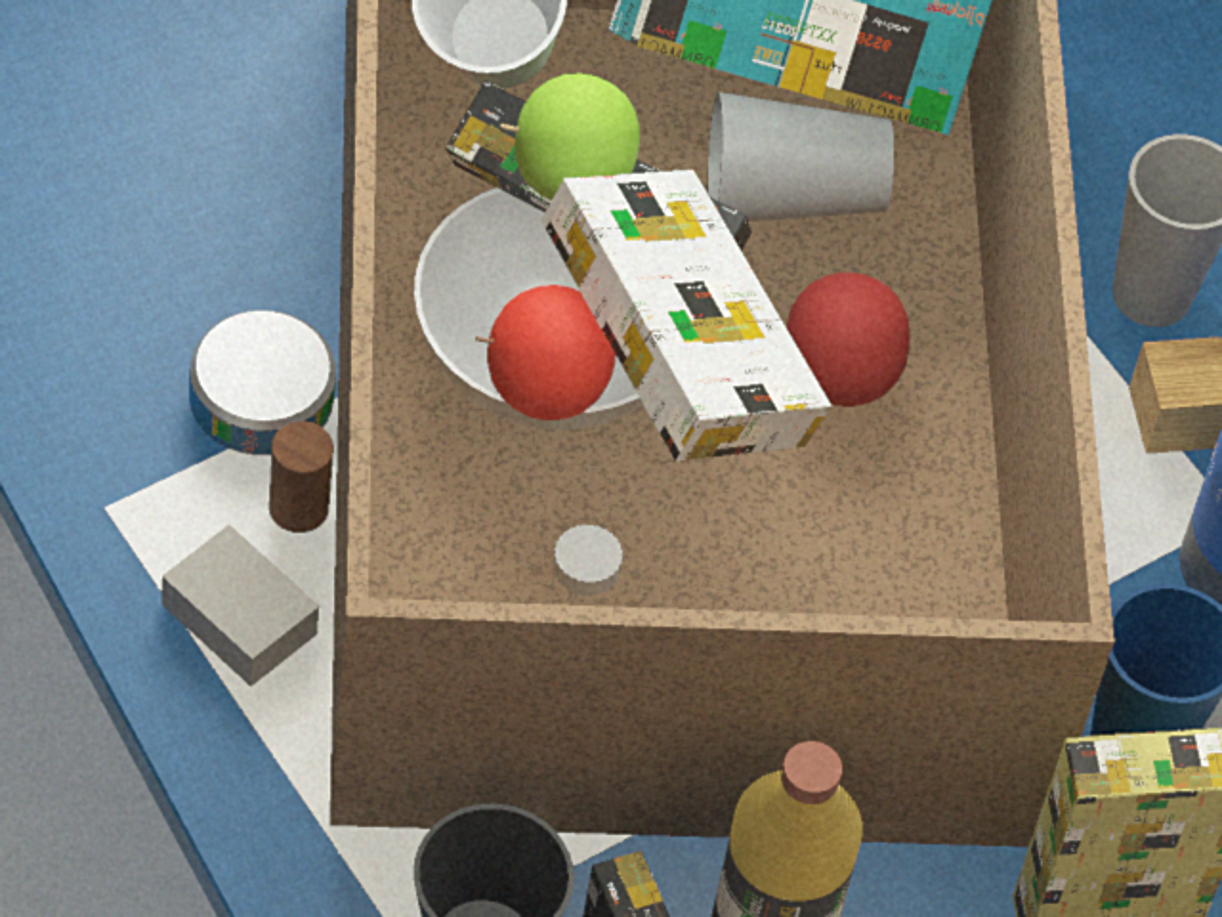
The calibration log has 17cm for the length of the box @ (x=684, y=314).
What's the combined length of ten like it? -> 170cm
